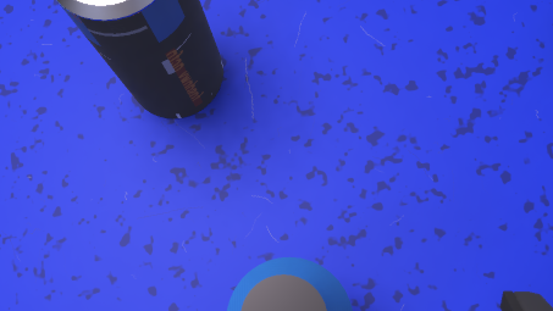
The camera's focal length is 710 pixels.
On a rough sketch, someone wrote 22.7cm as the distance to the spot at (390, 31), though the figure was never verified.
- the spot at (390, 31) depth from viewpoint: 39.5cm.
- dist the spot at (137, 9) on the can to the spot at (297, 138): 14.2cm.
